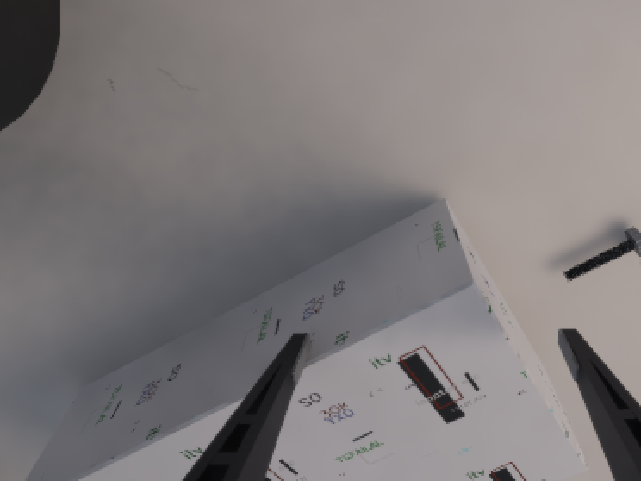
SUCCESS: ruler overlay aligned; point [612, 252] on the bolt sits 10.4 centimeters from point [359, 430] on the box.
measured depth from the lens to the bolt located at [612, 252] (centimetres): 15.5
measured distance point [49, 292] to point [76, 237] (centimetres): 2.5
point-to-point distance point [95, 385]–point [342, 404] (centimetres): 10.5
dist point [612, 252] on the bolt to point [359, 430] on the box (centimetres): 10.4
